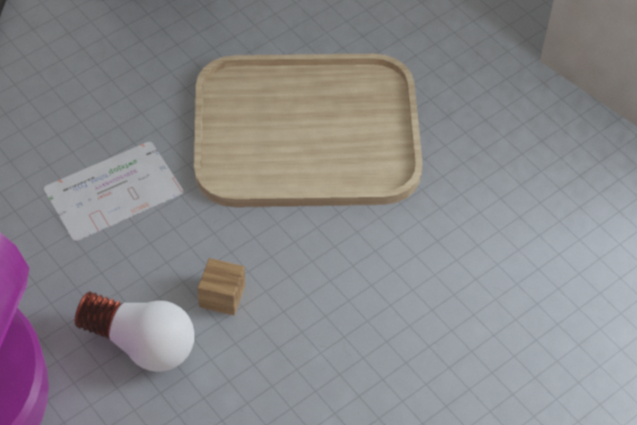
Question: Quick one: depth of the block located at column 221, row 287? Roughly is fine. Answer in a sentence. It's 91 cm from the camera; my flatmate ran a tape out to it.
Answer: The camera is separated from the block located at column 221, row 287 by 91 cm.

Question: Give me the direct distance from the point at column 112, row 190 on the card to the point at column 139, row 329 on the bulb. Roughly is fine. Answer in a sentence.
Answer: The 3D distance between the point at column 112, row 190 on the card and the point at column 139, row 329 on the bulb comes to 15 cm.

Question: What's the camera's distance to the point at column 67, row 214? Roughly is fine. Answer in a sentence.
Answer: The distance from the camera to the point at column 67, row 214 is 97 cm.

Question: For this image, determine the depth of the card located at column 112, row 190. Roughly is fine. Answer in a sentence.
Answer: The range from the camera to the card located at column 112, row 190 is 98 cm.

